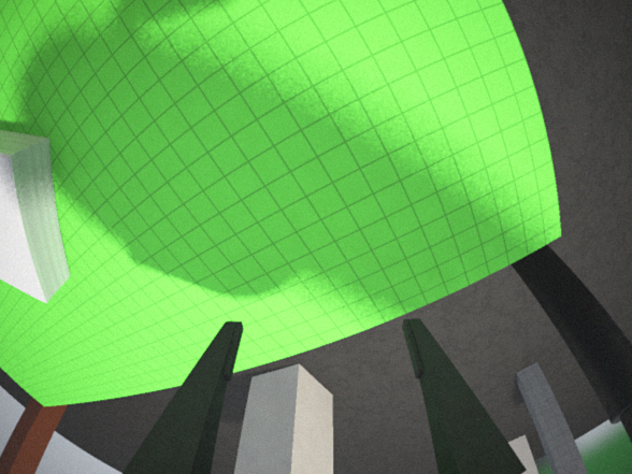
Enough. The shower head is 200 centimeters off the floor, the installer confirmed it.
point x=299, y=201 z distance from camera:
10.6 centimeters
